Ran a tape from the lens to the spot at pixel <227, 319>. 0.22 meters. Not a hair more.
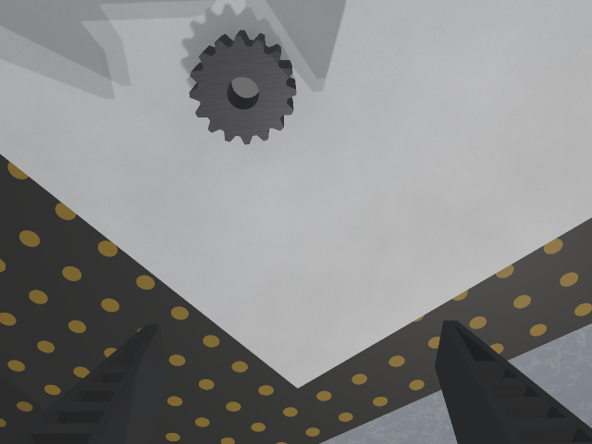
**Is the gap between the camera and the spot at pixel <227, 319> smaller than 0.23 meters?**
Yes

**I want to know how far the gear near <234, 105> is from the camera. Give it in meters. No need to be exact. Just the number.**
0.15

